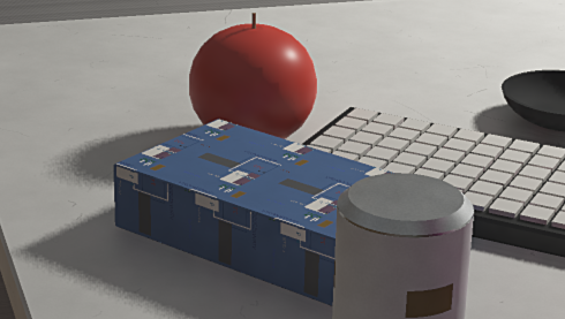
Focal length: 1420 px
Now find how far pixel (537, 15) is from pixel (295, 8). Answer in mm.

About 211 mm

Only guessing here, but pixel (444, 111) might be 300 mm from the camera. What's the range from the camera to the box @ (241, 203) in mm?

About 764 mm

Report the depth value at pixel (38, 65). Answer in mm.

About 1080 mm

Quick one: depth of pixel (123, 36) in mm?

About 1150 mm

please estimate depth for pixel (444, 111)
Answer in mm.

About 1012 mm

